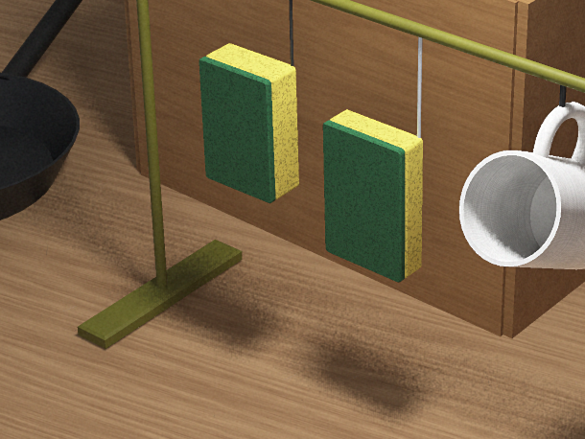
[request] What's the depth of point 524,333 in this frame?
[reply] approx. 1.43 metres
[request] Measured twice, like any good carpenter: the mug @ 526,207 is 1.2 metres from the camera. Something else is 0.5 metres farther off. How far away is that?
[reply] 1.7 metres
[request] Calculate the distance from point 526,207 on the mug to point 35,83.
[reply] approx. 0.65 metres
